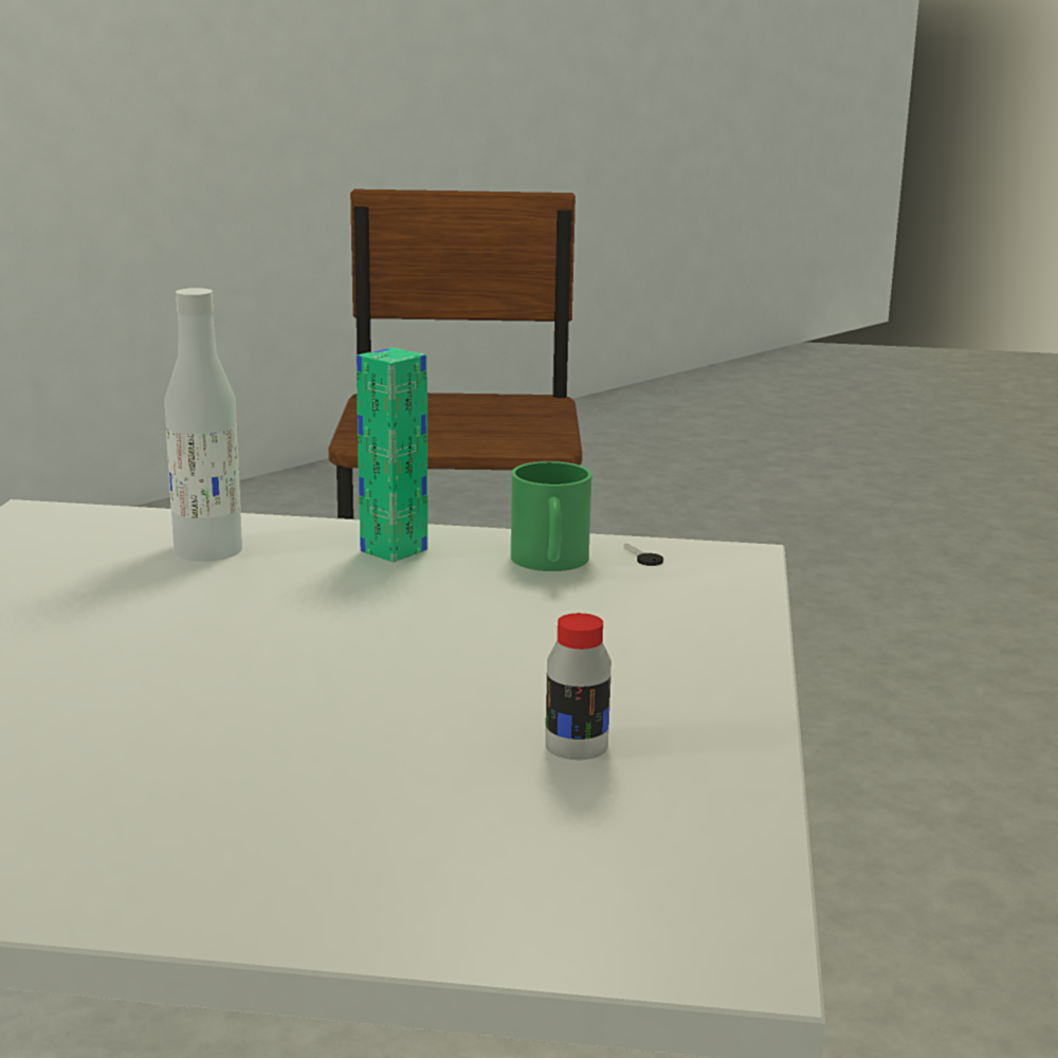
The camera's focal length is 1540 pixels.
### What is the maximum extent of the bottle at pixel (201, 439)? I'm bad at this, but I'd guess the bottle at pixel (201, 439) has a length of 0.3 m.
0.24 m, roughly.

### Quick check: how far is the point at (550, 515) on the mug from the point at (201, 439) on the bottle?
That's roughly 0.3 m.

